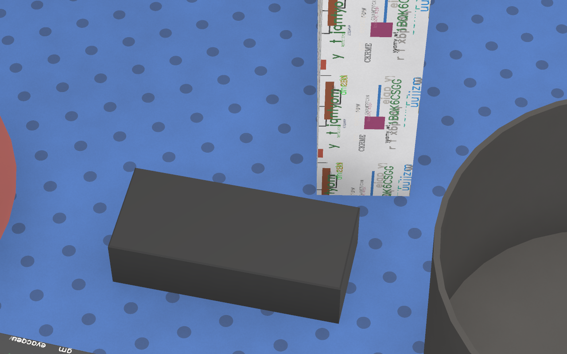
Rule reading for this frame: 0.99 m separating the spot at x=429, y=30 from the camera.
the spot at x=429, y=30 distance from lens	0.99 m
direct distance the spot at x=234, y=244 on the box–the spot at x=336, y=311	0.064 m
